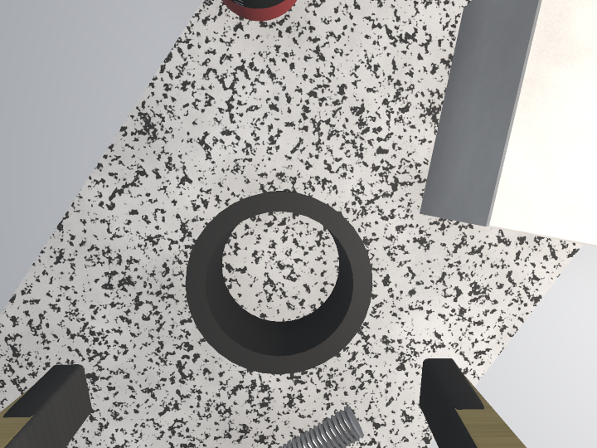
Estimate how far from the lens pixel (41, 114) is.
about 21.5 centimeters
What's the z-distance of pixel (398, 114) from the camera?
about 22.2 centimeters
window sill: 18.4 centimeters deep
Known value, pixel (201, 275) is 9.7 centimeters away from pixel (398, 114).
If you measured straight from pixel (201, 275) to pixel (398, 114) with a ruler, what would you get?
9.7 centimeters
